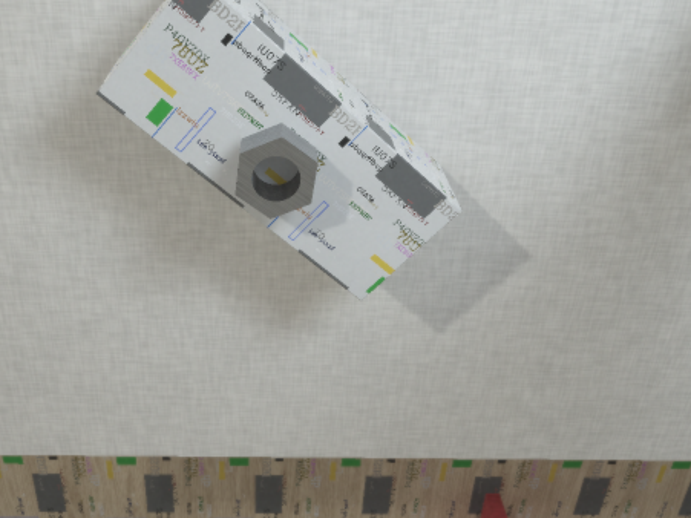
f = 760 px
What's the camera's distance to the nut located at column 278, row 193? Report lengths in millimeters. 389
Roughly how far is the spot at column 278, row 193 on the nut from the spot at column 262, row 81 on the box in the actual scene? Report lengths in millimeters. 56
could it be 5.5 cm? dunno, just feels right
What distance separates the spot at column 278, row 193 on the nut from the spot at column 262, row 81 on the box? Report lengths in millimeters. 56
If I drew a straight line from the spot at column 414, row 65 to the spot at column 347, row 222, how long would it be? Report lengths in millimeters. 102
